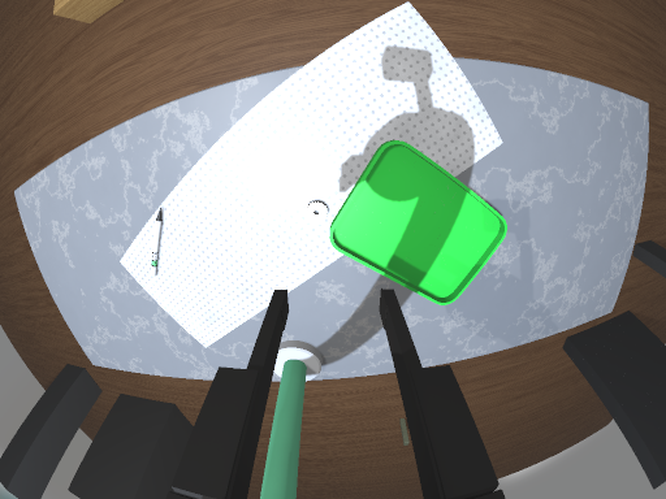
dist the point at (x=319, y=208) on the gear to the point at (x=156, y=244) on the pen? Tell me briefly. Somewhere around 25.5 centimetres.
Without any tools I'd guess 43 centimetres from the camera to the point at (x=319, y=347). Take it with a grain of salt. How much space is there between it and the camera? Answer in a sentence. The depth is 45.1 centimetres.
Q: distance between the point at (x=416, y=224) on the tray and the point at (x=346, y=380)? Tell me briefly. 136.4 centimetres or so.
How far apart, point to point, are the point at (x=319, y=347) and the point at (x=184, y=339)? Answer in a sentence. It comes to 25.8 centimetres.
